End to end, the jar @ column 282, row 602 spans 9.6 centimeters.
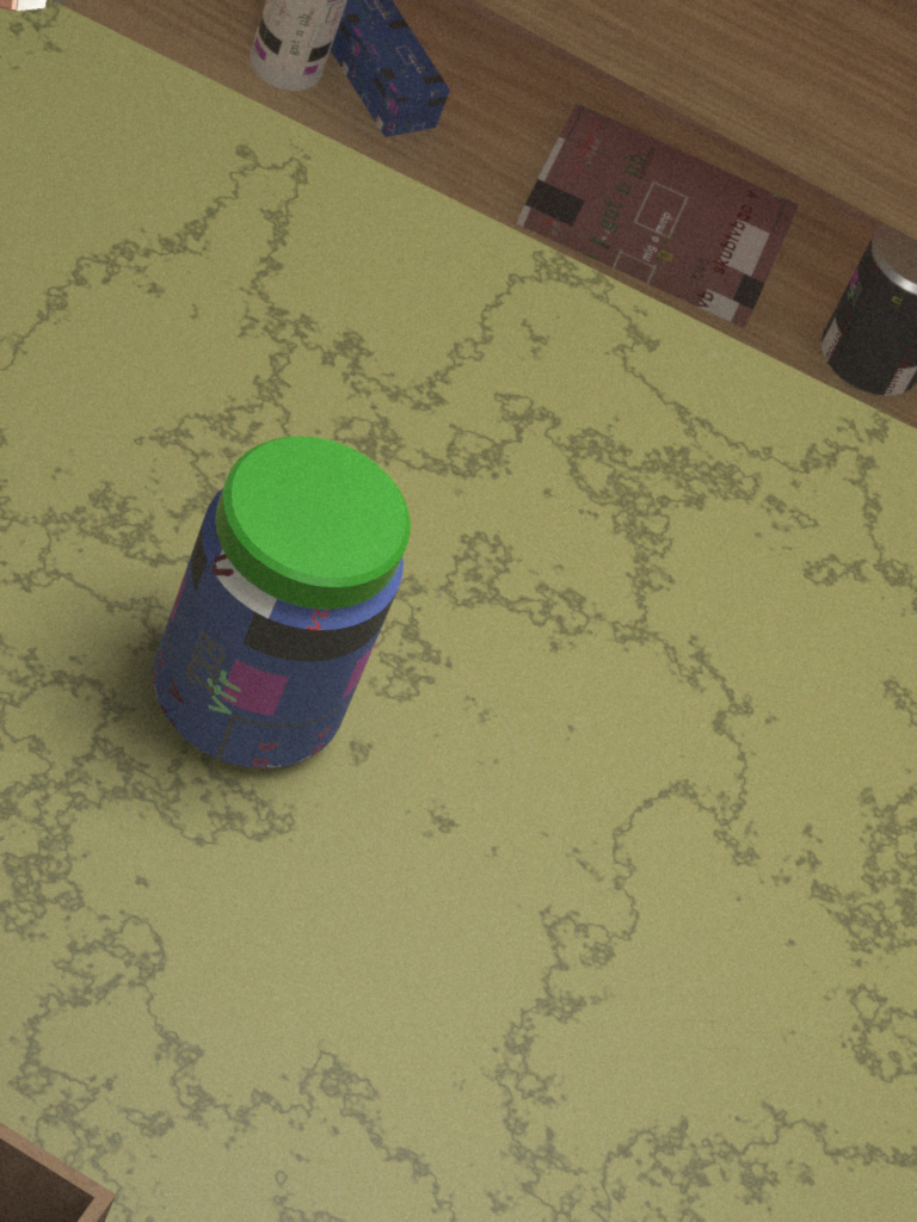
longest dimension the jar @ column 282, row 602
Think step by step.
Real size: about 9.6 cm (from the question)
There's nothing to calculate: the length is 9.6 cm.
